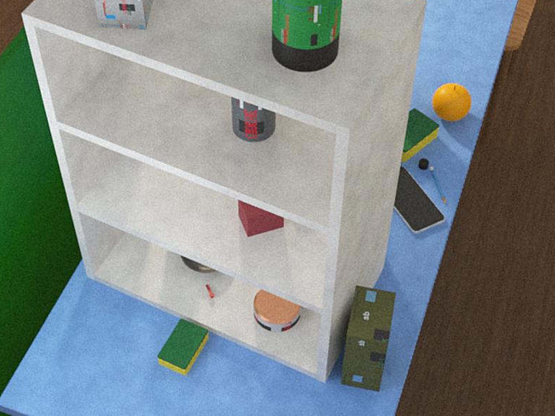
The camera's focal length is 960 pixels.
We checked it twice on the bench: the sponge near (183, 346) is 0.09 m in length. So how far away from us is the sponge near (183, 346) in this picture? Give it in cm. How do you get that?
Actual size = 9.0 cm, as given
Opposite edges: (169, 368), (196, 324)
Apparent size = √((196 − 169)² + (368 − 324)²) = 52 px
Depth = focal length × actual size ÷ apparent size = 960 × 9.0 ÷ 52 = 166.2 cm
